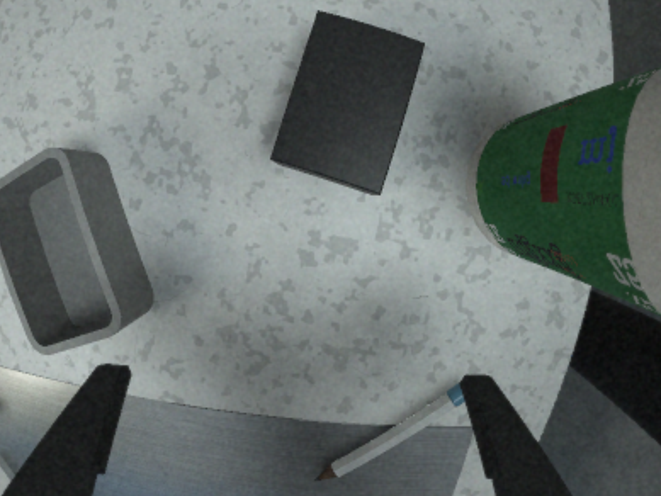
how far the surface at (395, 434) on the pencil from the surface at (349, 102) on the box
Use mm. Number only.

166

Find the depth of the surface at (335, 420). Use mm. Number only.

210

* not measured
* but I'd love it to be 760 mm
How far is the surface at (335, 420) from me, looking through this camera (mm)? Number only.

210

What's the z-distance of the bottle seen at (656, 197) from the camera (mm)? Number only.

66

